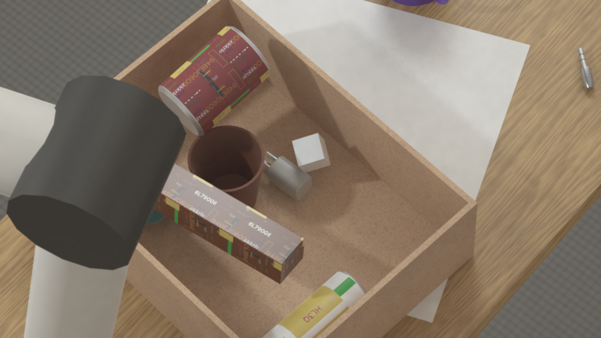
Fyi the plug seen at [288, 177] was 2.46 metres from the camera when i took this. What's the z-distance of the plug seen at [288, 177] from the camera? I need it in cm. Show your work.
Distance = 246.0 cm (your figure)
No estimate is needed, so the answer is 246.0 cm.
